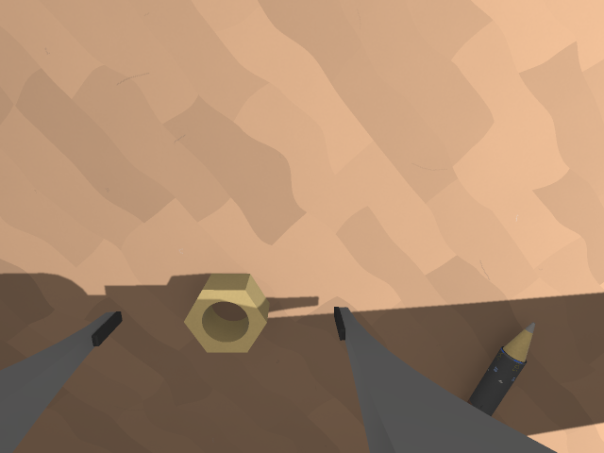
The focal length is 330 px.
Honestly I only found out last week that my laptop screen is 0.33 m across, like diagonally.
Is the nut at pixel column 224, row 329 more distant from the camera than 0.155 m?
No.

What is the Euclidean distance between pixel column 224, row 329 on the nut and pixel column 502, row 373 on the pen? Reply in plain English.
The straight-line distance between pixel column 224, row 329 on the nut and pixel column 502, row 373 on the pen is 0.113 m.

